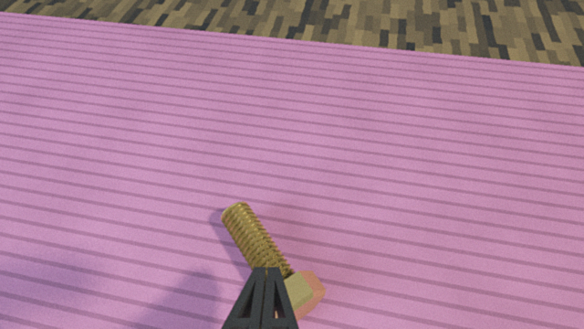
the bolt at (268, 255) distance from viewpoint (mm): 183
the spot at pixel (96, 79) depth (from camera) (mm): 312
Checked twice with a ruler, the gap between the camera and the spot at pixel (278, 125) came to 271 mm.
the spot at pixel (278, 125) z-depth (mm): 271
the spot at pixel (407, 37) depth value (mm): 1796
